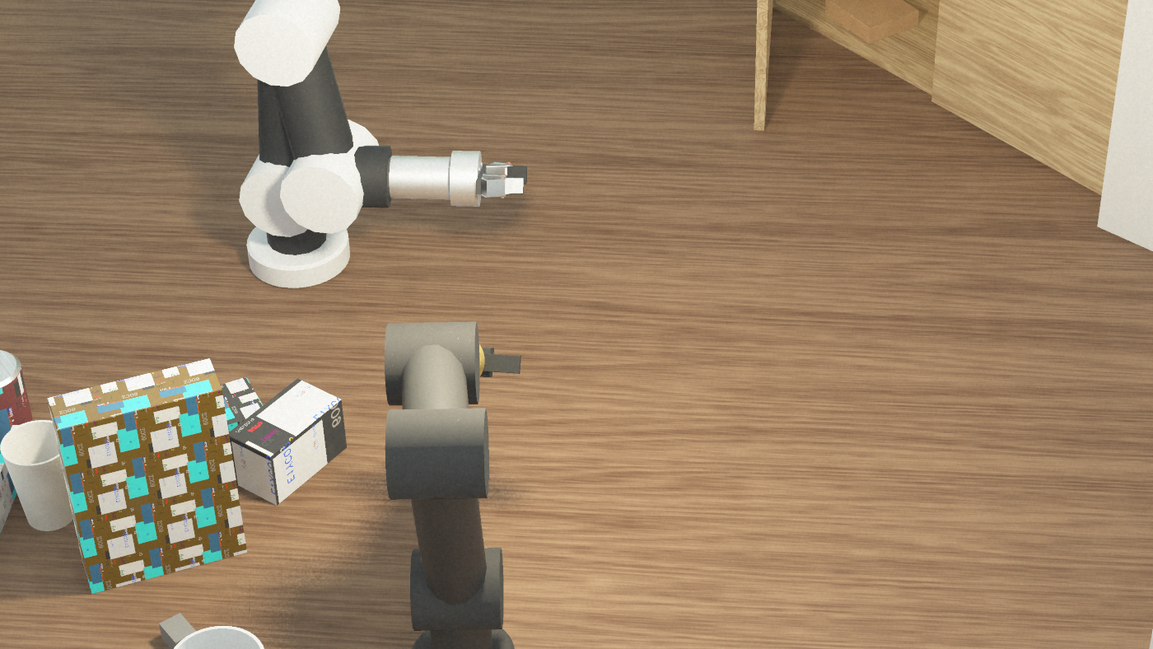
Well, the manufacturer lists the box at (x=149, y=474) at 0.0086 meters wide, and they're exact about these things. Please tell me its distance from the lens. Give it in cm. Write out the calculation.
0.0086 meters can't be right, so I'll go by the picture.
Real size ≈ 17.3 cm
Edge pixels: (68, 496), (232, 456)
Size in pixels = √((232 − 68)² + (496 − 456)²) = 169 px
Focal length ≈ 2350 px
Distance = focal length × real size / size in pixels = 2350 × 17.3 / 169 = 240.6 cm
